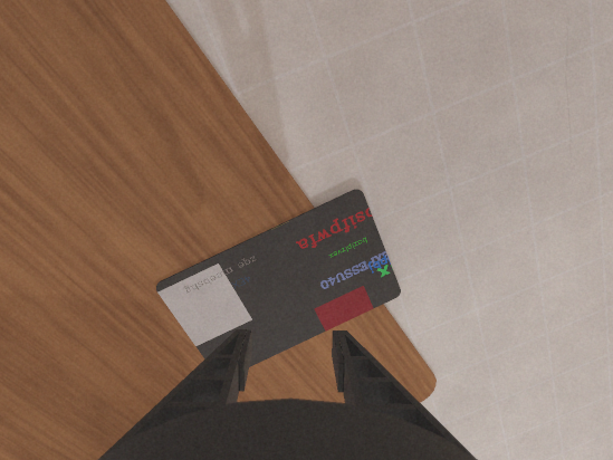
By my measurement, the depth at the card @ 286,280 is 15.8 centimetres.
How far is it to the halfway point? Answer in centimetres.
7.9 centimetres.
